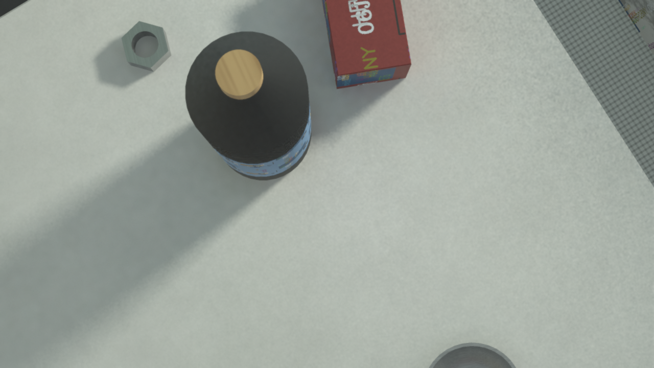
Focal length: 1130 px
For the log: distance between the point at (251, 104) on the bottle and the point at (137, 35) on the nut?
31.1 centimeters
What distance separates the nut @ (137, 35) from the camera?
103.2 centimeters
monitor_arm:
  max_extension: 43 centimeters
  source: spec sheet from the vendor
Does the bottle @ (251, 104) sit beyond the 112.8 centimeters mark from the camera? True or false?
false
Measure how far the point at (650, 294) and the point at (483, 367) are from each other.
16.7 centimeters
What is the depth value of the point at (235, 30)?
104.8 centimeters
